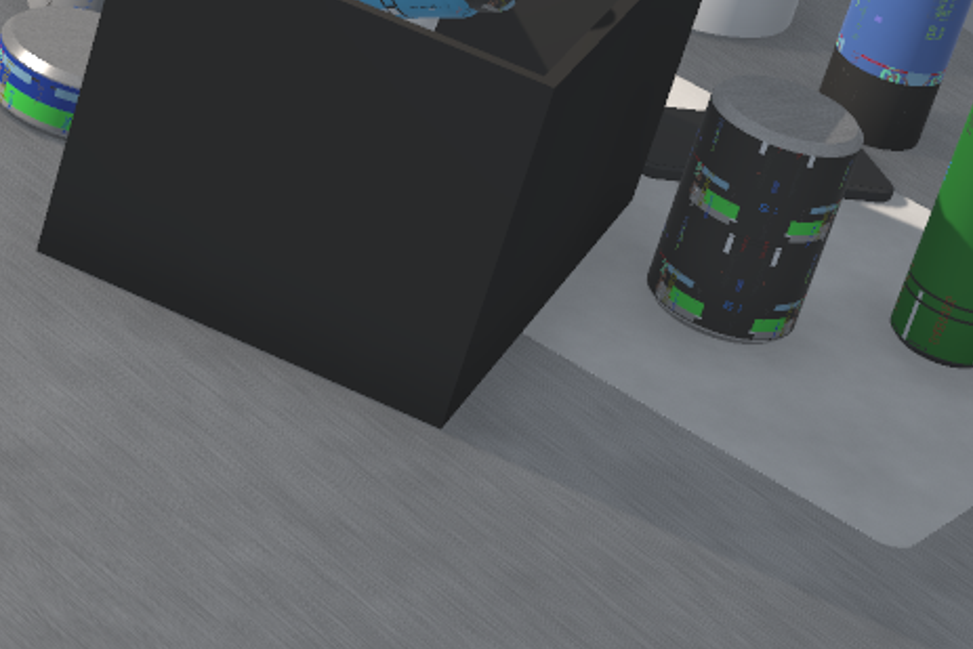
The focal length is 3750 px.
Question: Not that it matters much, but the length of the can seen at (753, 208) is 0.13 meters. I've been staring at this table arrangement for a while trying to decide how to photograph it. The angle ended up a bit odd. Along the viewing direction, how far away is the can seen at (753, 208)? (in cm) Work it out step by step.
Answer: Real size = 13.0 cm (from the question)
Edge pixels: (710, 334), (799, 84)
Size in the image = sqrt((799 - 710)**2 + (334 - 84)**2) = 265 px
Depth = focal length * real size / size in the image = 3750 * 13.0 / 265 = 184.0 cm
